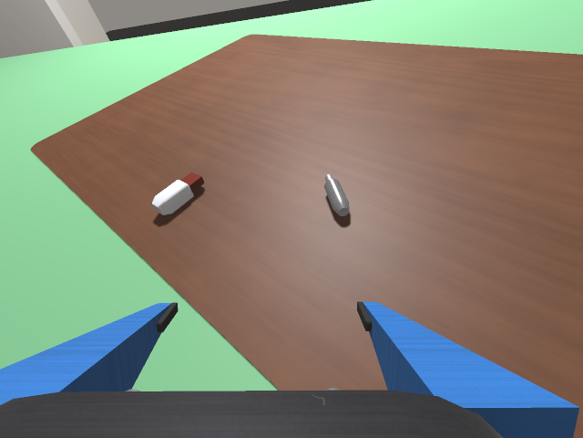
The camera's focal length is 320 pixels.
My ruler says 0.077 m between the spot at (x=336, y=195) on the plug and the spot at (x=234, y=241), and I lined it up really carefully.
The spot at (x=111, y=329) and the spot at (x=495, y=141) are 0.27 m apart.
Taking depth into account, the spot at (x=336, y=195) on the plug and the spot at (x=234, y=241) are 0.077 m apart.
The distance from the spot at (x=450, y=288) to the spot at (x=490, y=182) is 0.092 m.
